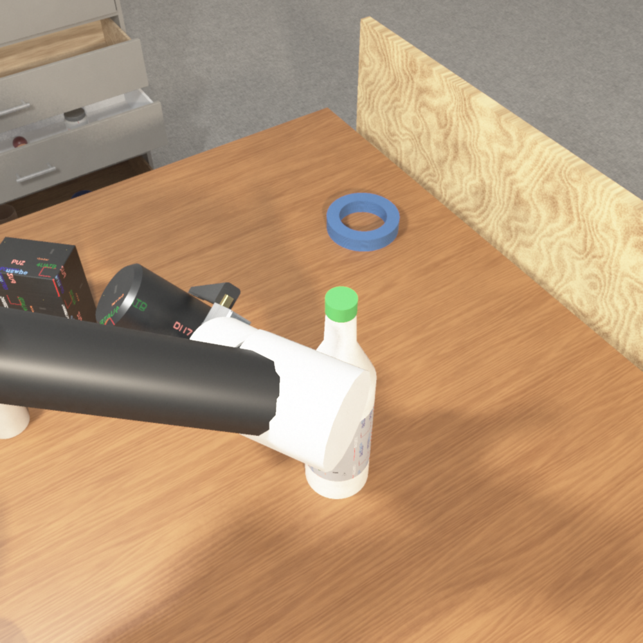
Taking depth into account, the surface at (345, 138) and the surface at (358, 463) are 29 inches apart.
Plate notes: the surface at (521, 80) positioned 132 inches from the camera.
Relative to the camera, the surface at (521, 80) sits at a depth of 132 inches.
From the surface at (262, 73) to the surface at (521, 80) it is 46 inches.
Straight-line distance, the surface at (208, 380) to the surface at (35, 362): 5 inches.
